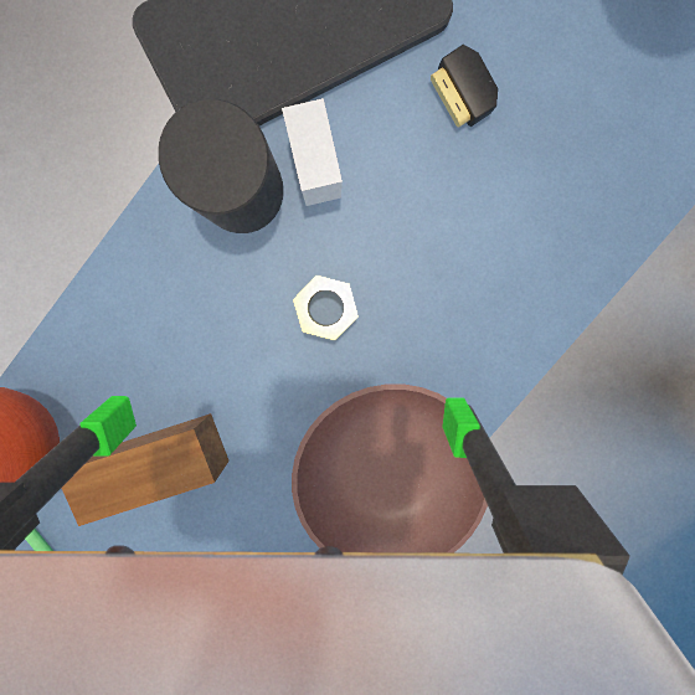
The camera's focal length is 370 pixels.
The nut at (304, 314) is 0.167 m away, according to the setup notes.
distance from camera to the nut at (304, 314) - 0.167 m
